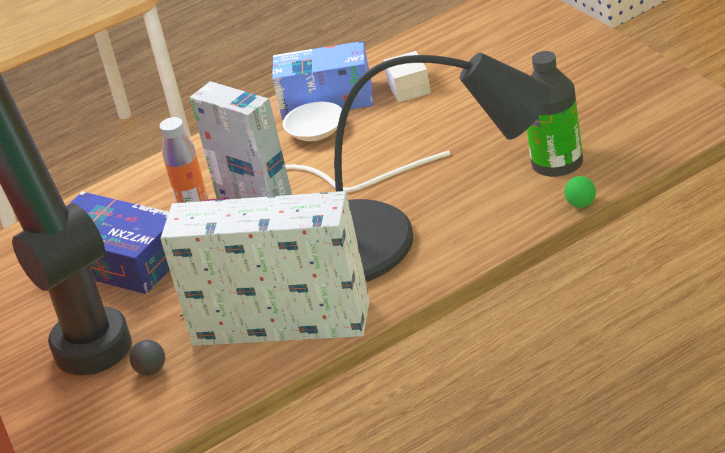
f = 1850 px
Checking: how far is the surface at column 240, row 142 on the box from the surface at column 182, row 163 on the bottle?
0.13 m.

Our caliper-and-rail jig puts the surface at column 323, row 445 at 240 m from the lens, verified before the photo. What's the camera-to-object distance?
It looks closer to 3.06 m, so I'd double-check that 240 m.

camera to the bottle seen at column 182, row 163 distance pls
2.42 m.

